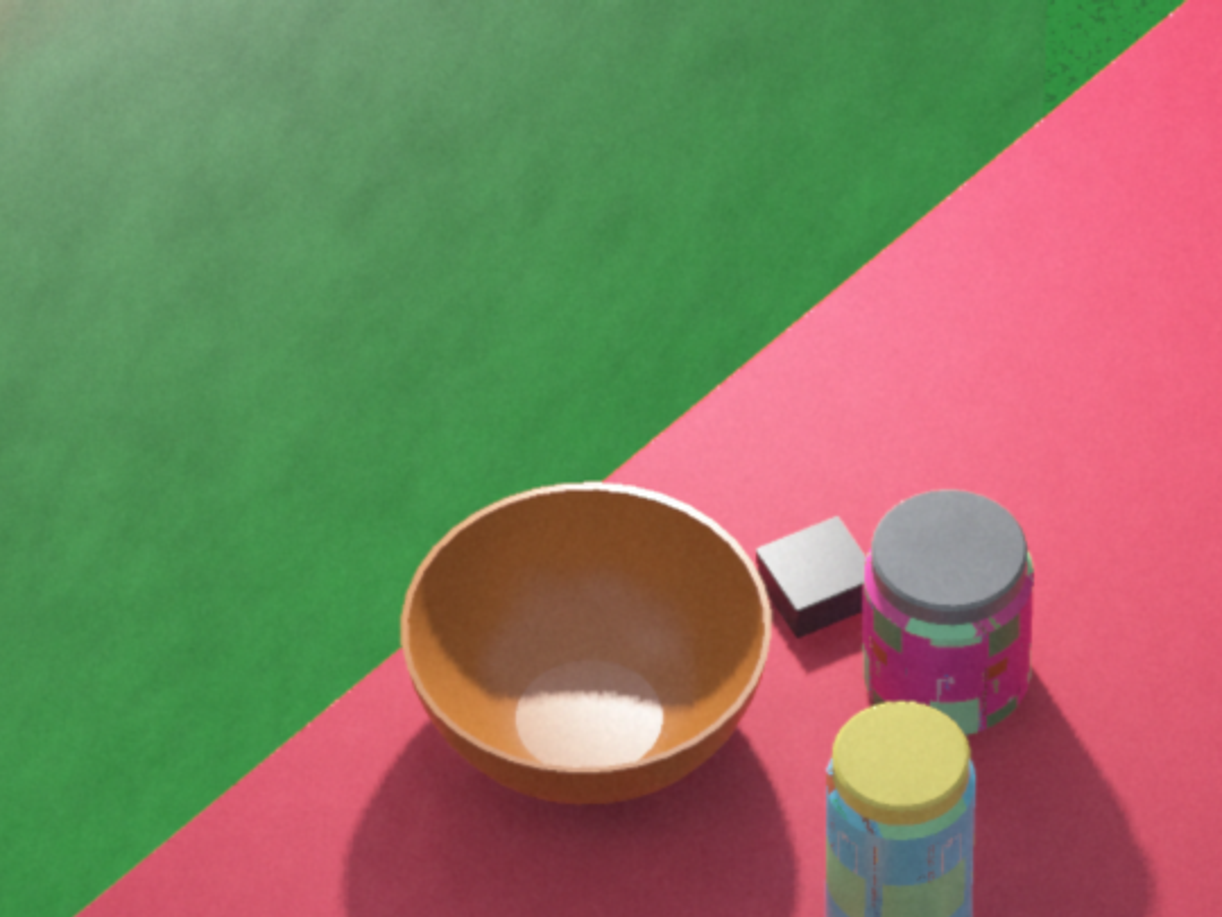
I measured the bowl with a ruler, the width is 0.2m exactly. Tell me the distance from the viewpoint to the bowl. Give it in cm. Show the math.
Actual span ≈ 20.0 cm (as stated)
Opposite edges: (403, 644), (768, 644)
Apparent span = 768 - 403 = 365 px
Focal length ≈ 8290 px
Distance from the camera = focal length * actual span / apparent span = 8290 * 20.0 / 365 = 454.2 cm
